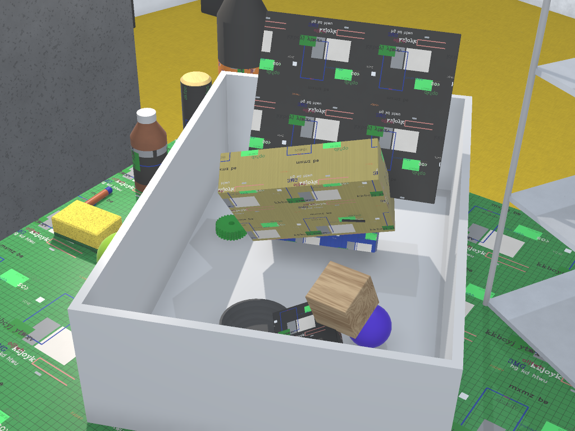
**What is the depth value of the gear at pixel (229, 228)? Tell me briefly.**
122.4 cm, roughly.

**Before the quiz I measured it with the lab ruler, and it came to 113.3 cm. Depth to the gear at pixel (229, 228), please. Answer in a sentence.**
The camera is 113.3 cm from the gear at pixel (229, 228).

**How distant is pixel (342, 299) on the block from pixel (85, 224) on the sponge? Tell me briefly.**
Straight line: 42.8 cm.

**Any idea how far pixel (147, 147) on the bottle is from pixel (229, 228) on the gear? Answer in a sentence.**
It comes to 18 cm.

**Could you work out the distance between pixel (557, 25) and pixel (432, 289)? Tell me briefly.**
Straight line: 320.5 cm.

